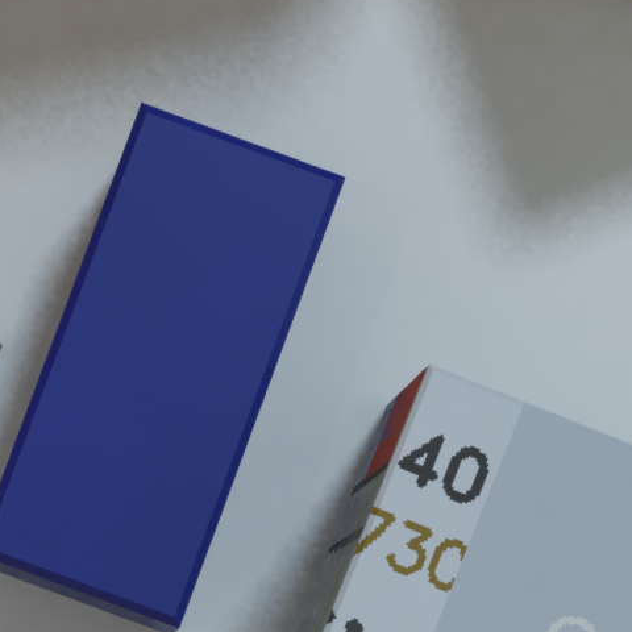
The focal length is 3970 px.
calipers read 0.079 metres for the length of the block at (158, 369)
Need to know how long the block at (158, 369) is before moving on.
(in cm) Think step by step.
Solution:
True span ~ 7.9 cm (given)
There's nothing to calculate: the length is 7.9 cm.
